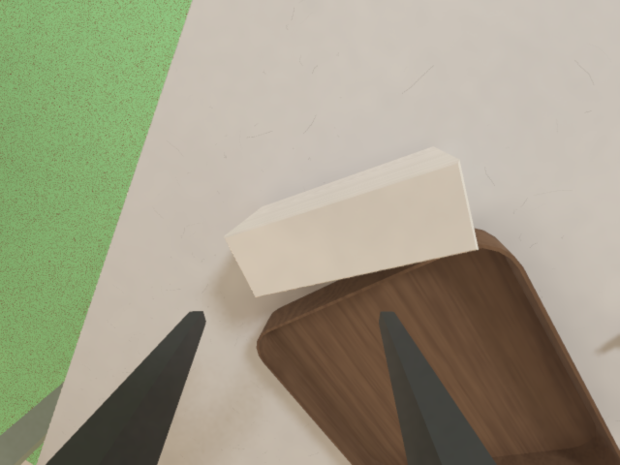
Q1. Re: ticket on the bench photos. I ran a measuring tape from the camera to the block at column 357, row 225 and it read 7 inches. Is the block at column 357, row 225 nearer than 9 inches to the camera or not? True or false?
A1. true

